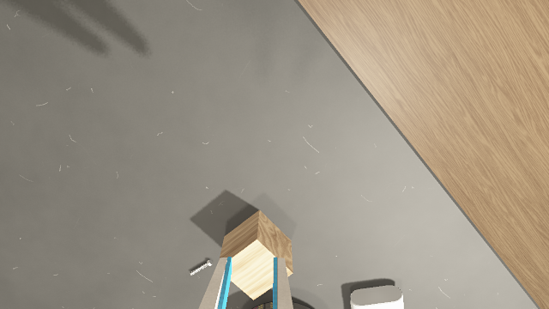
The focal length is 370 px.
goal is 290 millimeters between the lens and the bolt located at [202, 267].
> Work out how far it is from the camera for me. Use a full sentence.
The distance from the camera to the bolt located at [202, 267] is 302 millimeters.
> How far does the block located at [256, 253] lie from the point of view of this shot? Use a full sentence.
The range from the camera to the block located at [256, 253] is 254 millimeters.
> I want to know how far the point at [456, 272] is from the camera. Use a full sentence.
The distance from the camera to the point at [456, 272] is 307 millimeters.
